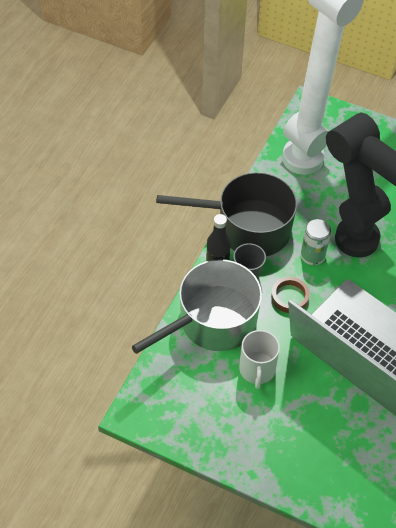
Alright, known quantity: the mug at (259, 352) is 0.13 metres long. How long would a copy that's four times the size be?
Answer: It works out to 0.52 metres.
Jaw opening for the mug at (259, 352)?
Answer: 0.09 metres wide.
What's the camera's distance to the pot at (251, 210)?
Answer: That's 2.6 metres.
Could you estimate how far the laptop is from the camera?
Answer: The camera is 2.38 metres from the laptop.
